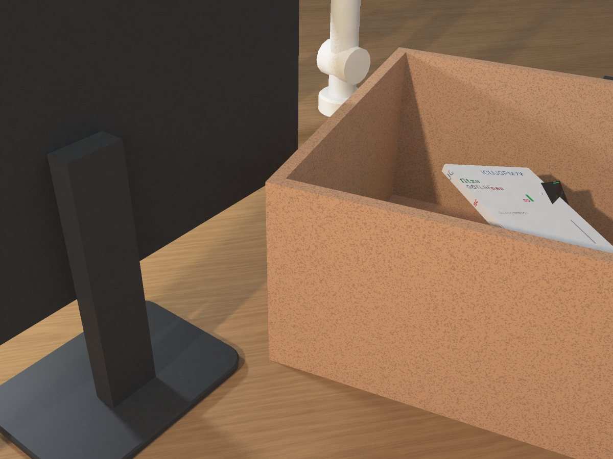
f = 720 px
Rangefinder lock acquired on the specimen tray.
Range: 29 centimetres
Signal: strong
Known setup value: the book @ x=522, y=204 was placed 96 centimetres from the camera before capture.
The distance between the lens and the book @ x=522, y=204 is 96 centimetres.
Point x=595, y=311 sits 72.2 centimetres from the camera.
